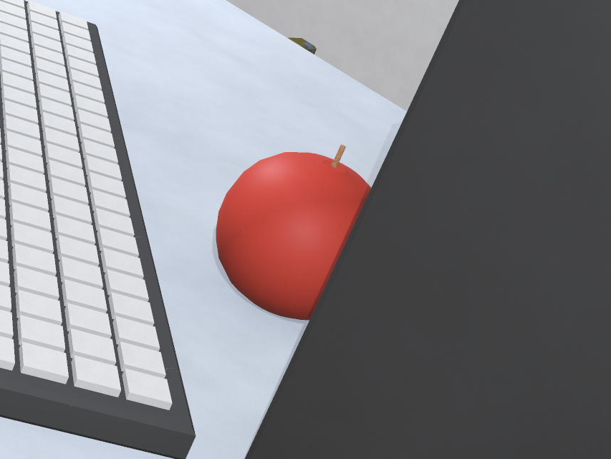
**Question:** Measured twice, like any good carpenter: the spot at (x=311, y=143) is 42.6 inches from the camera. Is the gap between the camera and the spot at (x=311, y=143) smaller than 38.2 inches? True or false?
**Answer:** False.

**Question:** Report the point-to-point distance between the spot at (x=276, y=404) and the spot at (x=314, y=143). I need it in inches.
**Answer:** The vector from the spot at (x=276, y=404) to the spot at (x=314, y=143) has a length of 19.8 inches.

